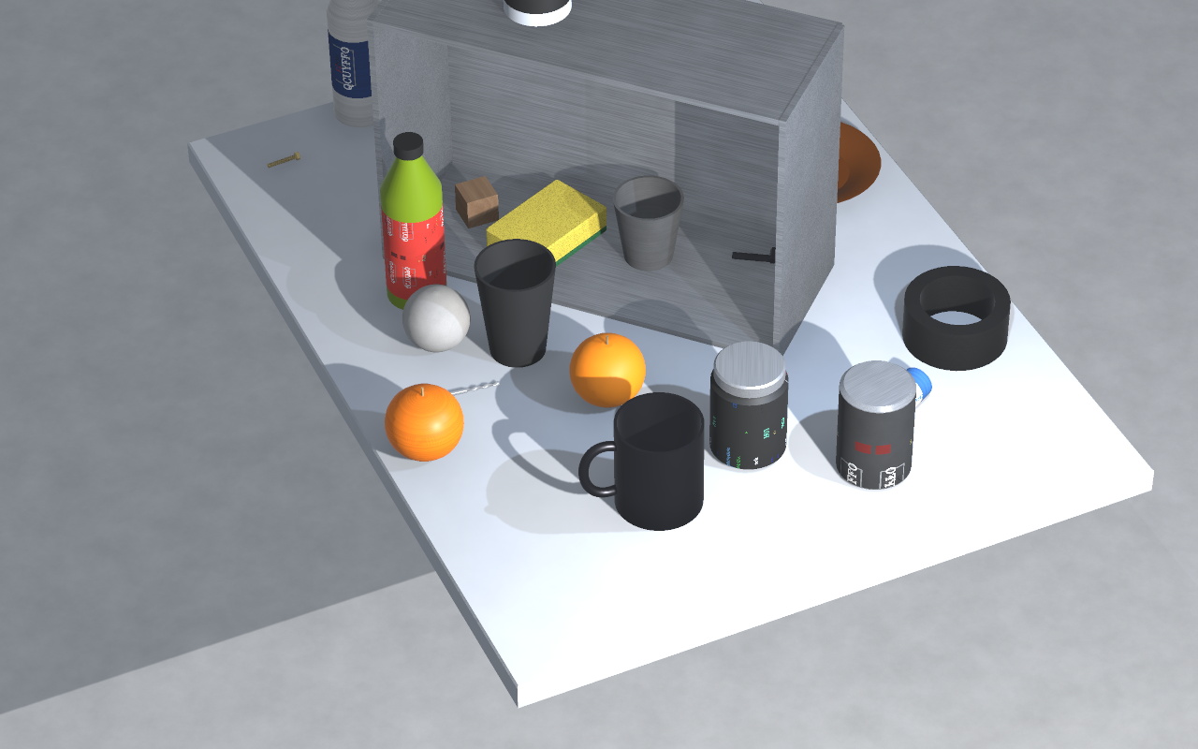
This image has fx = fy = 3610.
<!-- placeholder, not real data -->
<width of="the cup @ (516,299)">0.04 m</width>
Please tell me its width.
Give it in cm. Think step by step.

Distance ≈ 359.1 cm
Endpoints: (482, 309), (551, 296)
Apparent size = sqrt((551 - 482)^2 + (309 - 296)^2) = 70 px
Physical size = distance * apparent size / focal length = 359.1 * 70 / 3610 = 7.0 cm
